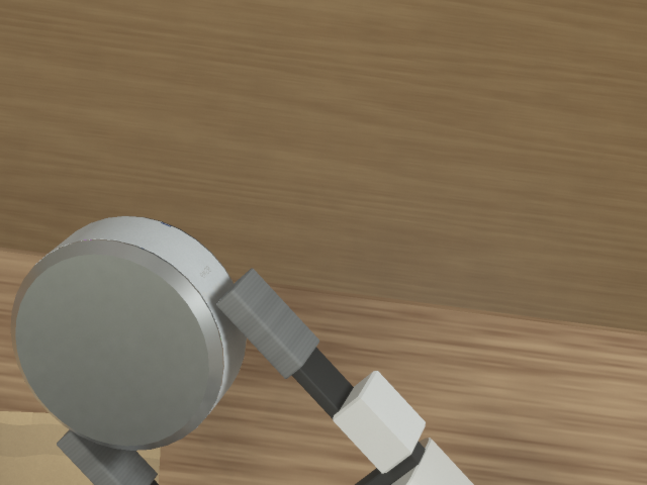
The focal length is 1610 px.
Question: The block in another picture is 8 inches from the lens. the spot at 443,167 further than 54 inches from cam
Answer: yes

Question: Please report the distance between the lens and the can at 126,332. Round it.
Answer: 23 inches

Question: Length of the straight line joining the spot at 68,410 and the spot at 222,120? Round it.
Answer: 42 inches

